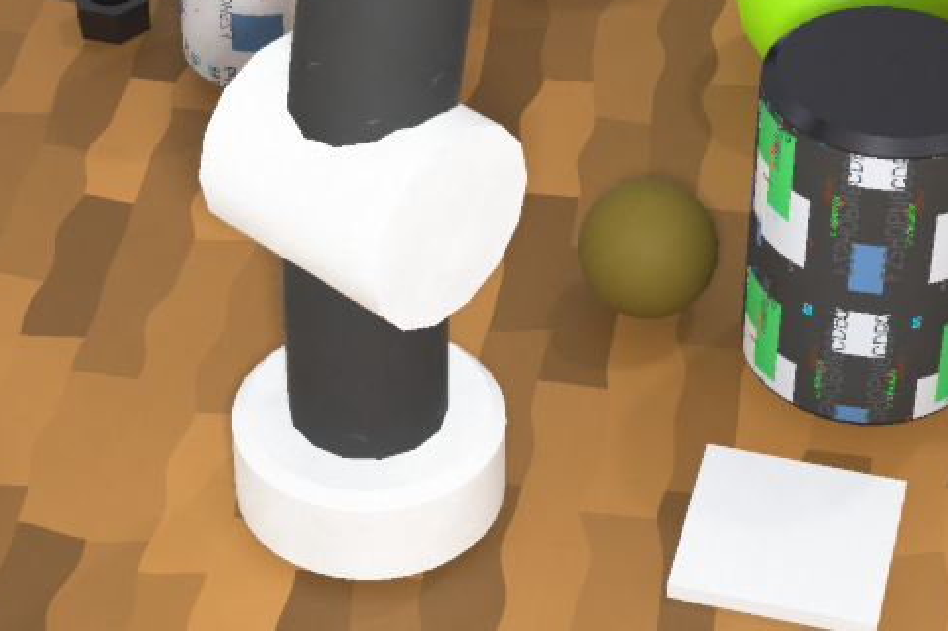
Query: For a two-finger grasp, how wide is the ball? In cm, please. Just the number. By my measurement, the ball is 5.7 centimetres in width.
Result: 5.7
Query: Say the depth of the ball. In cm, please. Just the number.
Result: 116.6
